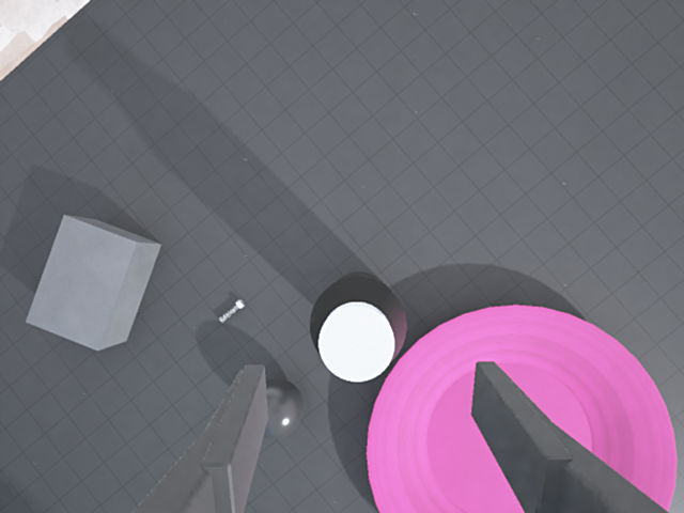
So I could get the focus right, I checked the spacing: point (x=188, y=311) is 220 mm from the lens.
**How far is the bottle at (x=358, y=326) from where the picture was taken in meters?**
~0.113 m

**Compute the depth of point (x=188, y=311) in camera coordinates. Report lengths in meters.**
0.22 m

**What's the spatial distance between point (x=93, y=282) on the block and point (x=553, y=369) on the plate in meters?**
~0.259 m

